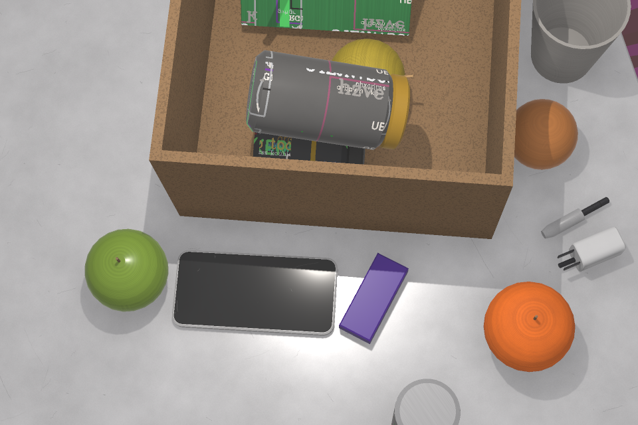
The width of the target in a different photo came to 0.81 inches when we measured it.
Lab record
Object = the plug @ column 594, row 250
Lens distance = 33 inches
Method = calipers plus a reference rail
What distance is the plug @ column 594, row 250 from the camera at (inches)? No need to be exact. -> 33 inches
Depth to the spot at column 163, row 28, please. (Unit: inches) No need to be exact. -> 36 inches
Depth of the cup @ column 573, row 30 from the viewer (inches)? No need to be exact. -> 36 inches
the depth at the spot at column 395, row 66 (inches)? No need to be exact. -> 33 inches
